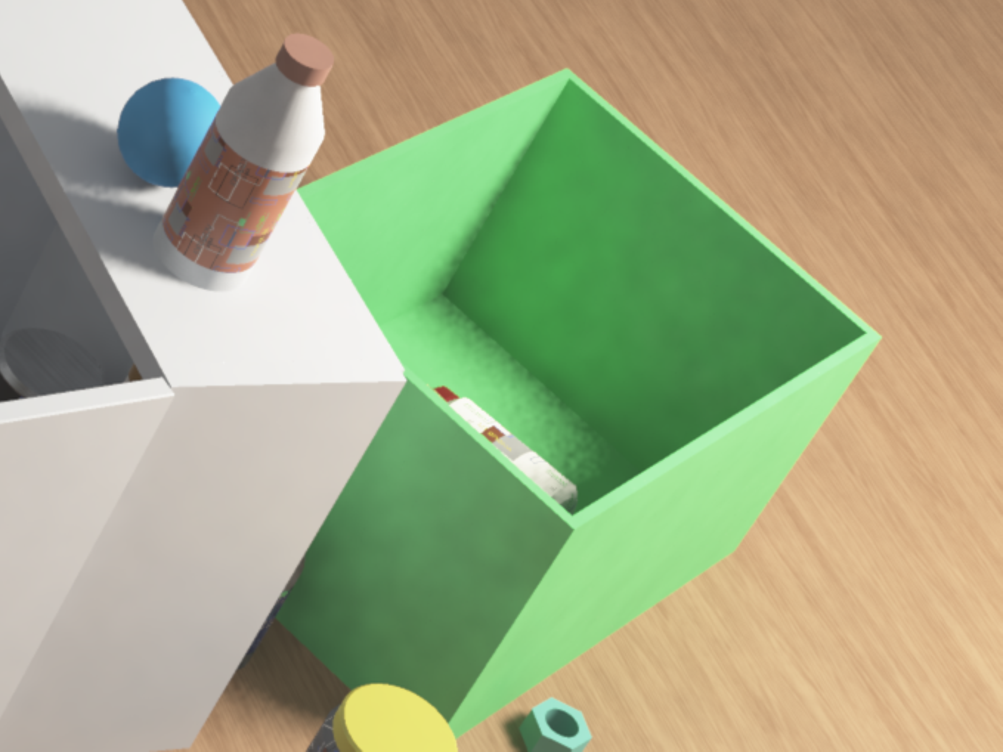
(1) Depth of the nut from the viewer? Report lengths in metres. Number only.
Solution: 2.48
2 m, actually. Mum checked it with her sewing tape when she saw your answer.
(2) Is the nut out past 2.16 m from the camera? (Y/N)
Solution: N
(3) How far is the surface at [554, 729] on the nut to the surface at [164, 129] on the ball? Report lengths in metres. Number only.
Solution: 0.46
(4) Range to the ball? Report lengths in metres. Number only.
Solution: 1.72
